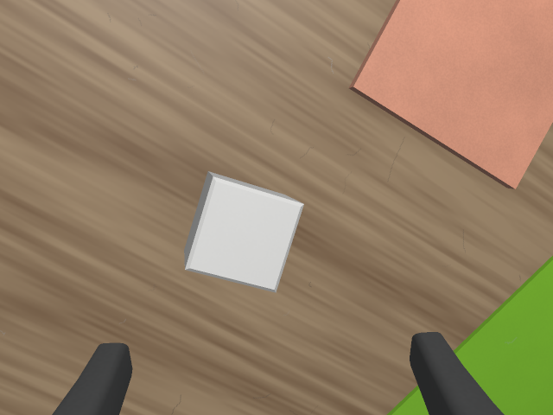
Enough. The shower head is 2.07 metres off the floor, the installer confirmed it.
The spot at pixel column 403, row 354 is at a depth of 0.194 metres.
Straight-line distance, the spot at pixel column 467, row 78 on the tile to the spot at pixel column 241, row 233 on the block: 0.106 metres.
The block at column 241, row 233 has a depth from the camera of 0.144 metres.
